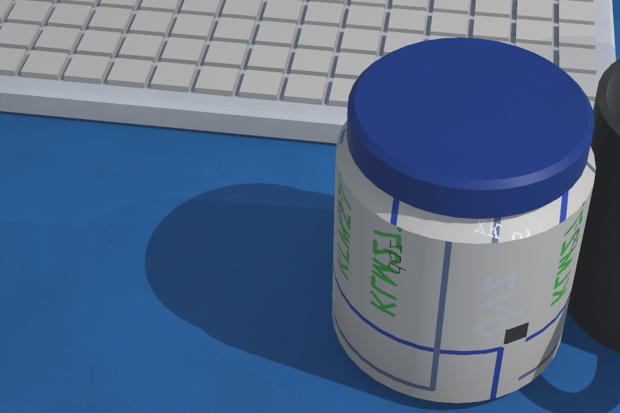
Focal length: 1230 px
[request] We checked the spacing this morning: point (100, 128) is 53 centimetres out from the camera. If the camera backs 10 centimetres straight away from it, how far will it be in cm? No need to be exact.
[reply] Going by the figure you gave, it's 63 centimetres.
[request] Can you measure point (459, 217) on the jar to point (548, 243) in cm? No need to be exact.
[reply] I get 3 centimetres.
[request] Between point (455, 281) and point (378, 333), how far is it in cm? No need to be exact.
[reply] I get 4 centimetres.
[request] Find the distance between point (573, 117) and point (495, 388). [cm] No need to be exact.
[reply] I get 10 centimetres.
